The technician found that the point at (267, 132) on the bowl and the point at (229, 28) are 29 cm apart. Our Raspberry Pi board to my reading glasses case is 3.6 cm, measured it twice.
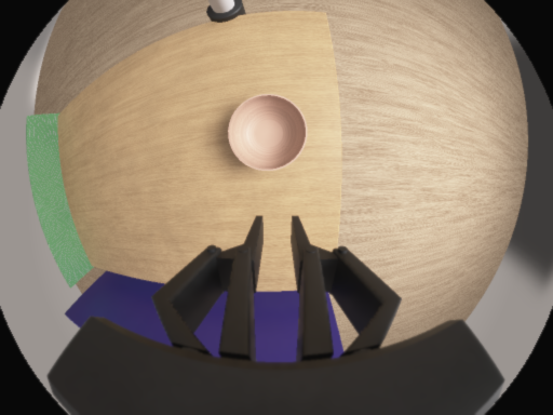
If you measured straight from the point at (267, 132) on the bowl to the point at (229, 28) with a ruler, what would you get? 29 cm
